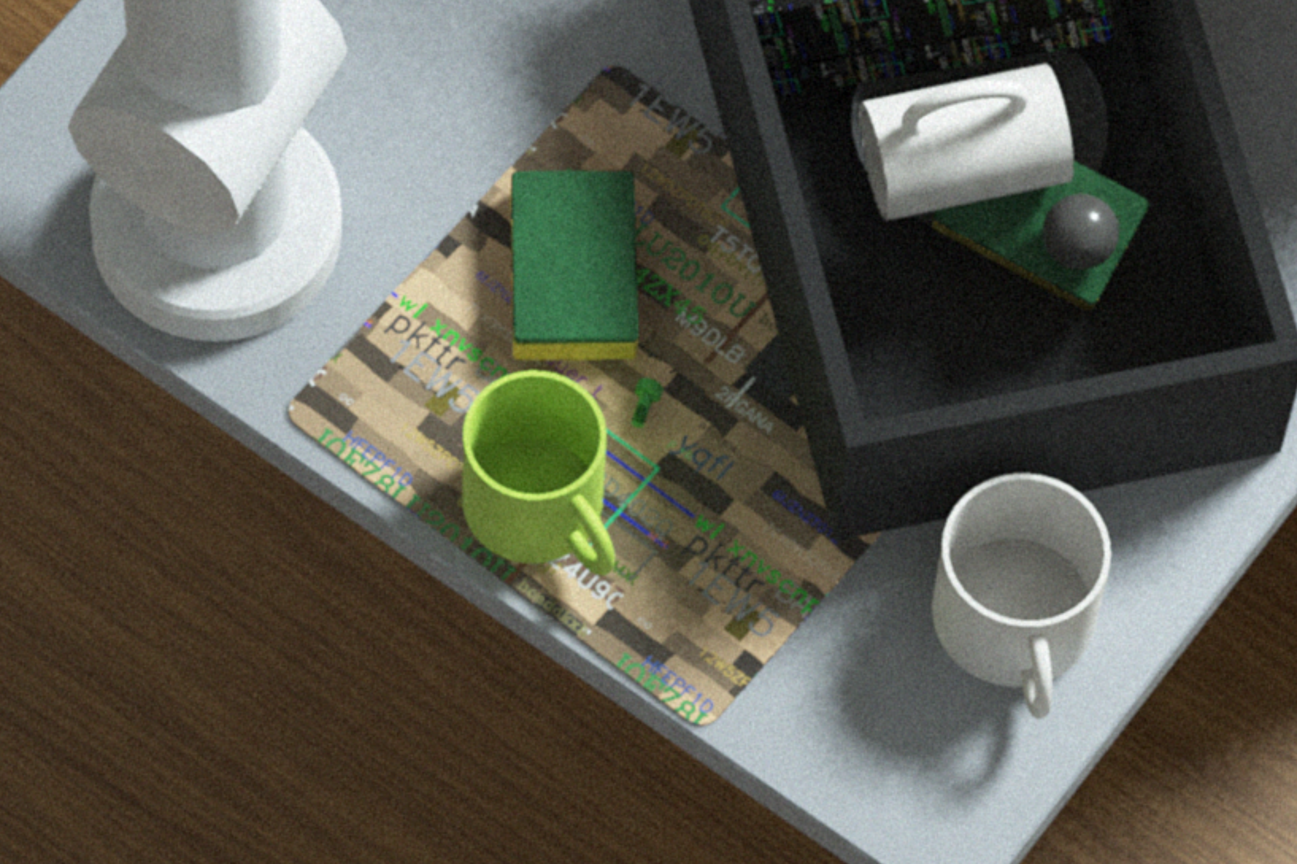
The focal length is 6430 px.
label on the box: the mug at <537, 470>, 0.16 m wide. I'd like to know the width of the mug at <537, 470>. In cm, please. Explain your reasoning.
Physical span = 16.0 cm (from the question)
So the width is 16.0 cm.
